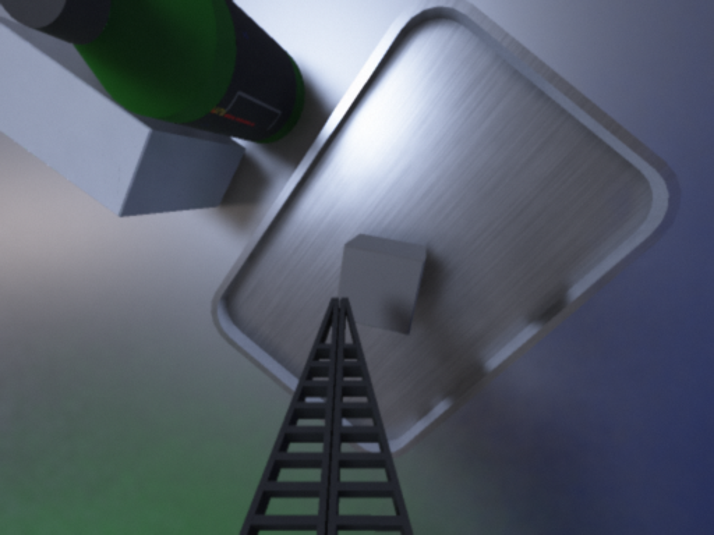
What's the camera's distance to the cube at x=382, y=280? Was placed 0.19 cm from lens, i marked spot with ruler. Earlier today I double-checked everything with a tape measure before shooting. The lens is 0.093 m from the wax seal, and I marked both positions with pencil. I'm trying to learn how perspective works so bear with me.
That 0.19 cm doesn't fit this picture. I'd estimate 0.191 m.
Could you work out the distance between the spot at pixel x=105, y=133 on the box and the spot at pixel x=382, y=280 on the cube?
0.162 m.
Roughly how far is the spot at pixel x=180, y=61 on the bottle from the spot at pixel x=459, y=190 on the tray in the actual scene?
0.164 m.
